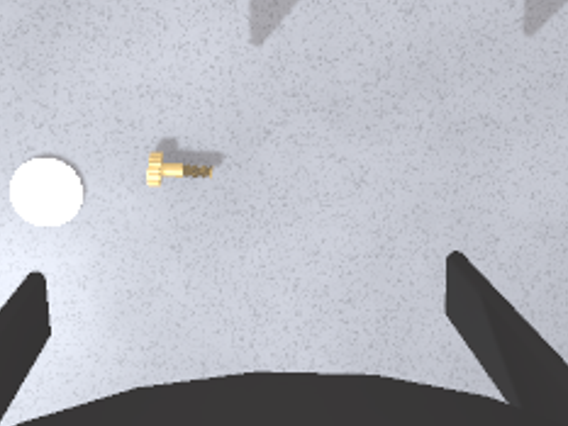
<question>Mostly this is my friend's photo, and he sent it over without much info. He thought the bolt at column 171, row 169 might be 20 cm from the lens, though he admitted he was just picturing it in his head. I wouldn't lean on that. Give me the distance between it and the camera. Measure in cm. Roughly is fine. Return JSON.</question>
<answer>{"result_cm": 23}</answer>
